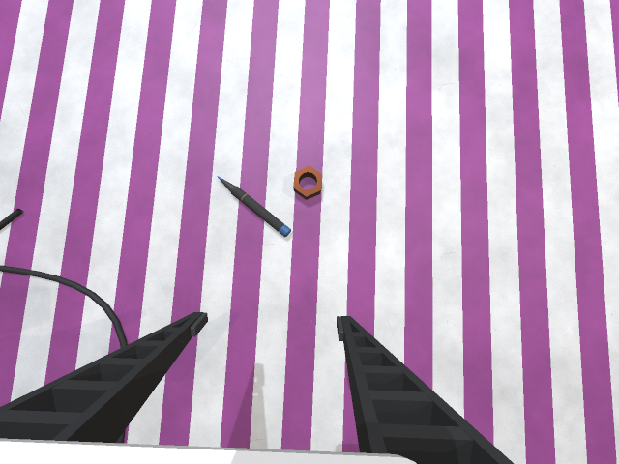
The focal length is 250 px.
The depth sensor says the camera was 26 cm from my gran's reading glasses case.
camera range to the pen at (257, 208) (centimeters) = 23
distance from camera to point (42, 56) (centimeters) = 25.4
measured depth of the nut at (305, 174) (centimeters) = 23.4
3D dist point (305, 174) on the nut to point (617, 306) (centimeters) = 31.5
